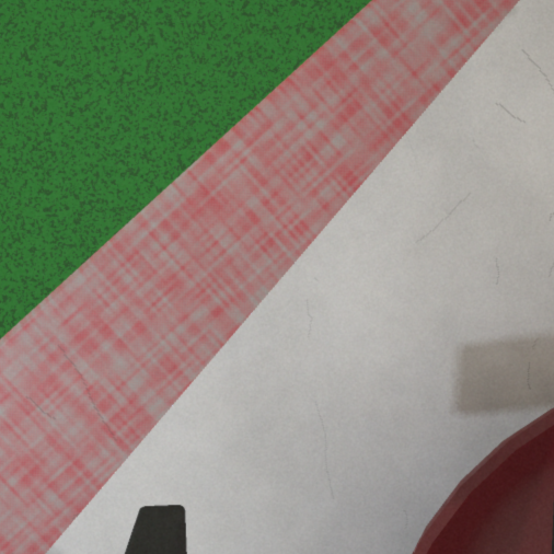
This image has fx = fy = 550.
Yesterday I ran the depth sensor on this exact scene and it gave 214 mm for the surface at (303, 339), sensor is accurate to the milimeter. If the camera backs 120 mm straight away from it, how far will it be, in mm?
334 mm
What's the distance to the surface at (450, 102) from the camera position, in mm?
approximately 210 mm
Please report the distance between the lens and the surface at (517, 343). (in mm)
approximately 218 mm
